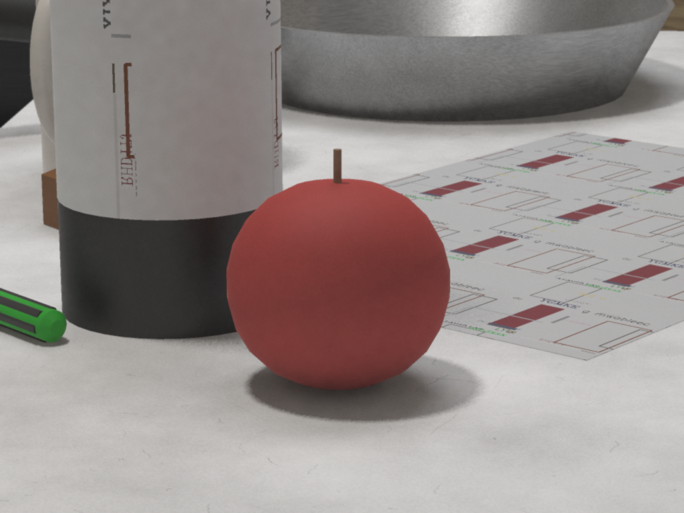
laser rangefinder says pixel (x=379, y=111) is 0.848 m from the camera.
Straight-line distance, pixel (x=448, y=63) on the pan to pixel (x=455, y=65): 0.003 m.
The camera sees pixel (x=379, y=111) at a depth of 0.848 m.
